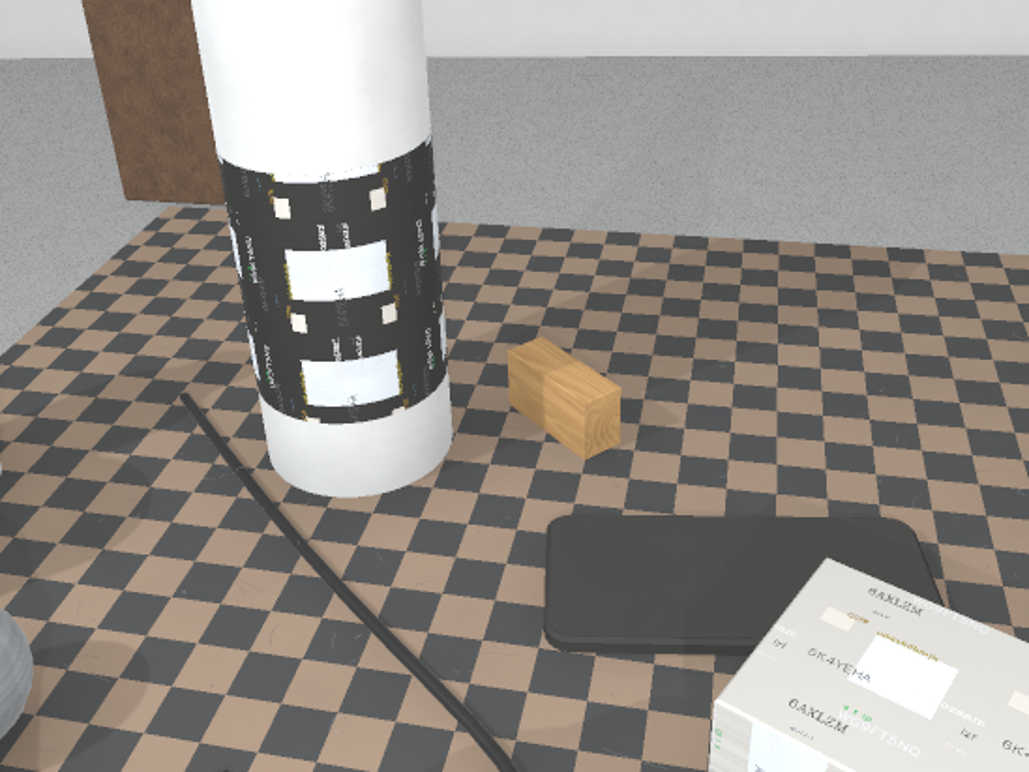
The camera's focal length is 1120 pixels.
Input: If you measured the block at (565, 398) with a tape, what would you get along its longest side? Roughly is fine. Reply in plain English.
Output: I make the block at (565, 398) about 7 cm.
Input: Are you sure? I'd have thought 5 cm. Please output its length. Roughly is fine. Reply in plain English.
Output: Estimated 7 cm.
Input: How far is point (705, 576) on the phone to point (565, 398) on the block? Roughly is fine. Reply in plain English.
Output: Roughly 11 cm in a straight line.
